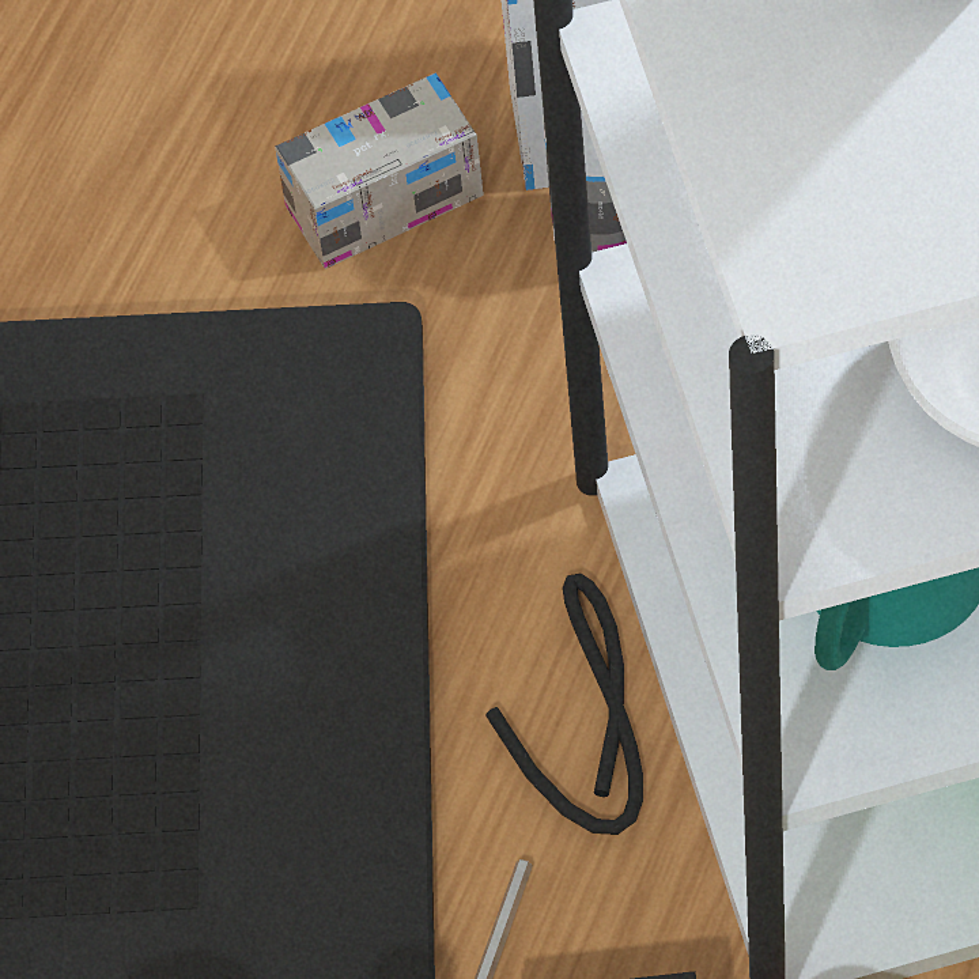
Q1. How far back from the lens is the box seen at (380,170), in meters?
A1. 2.18

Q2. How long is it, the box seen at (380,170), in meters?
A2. 0.09

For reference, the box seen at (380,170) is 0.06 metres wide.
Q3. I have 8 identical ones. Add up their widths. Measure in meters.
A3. 0.48

